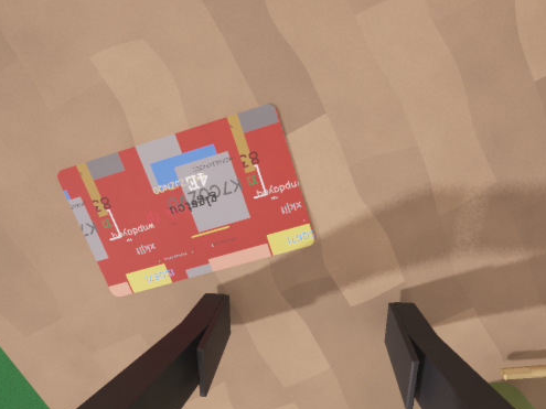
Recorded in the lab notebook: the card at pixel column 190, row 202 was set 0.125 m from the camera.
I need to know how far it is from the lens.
0.125 m
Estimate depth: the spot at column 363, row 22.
0.106 m
